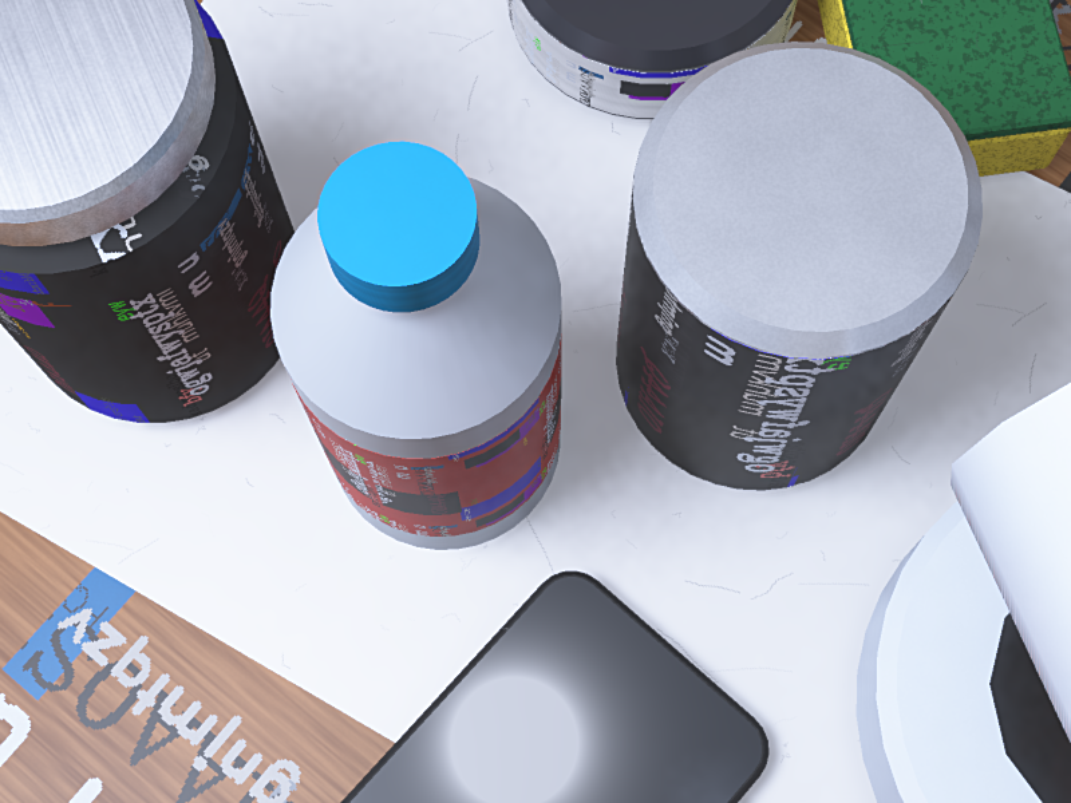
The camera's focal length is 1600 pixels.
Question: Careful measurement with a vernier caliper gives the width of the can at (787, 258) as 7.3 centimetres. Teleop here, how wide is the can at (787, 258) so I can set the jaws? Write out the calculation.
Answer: True size ≈ 7.3 cm (your figure)
Answer: 7.3 cm
